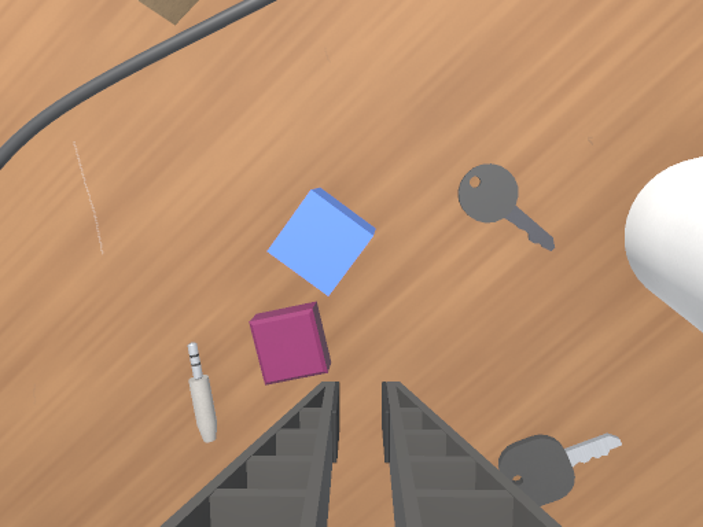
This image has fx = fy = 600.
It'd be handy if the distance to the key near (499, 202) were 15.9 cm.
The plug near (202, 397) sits 22.8 cm from the camera.
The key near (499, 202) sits 21.3 cm from the camera.
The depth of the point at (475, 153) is 21.4 cm.
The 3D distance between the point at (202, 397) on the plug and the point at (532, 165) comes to 14.9 cm.
